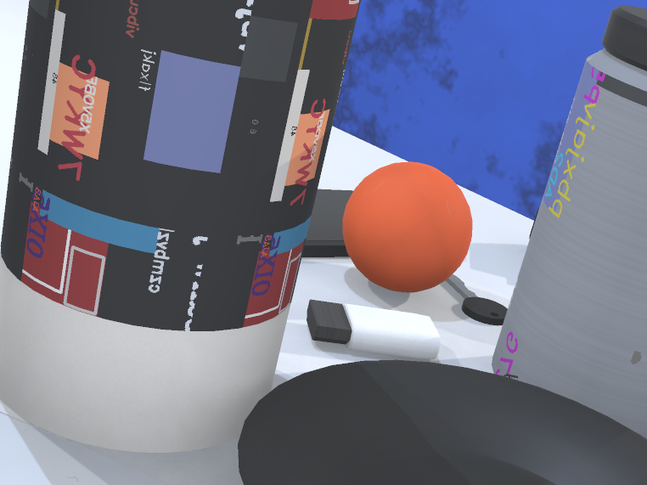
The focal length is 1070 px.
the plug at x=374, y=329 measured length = 5.1 cm
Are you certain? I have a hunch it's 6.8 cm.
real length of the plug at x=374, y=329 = 5.1 cm
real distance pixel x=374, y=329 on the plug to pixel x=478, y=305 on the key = 8.3 cm
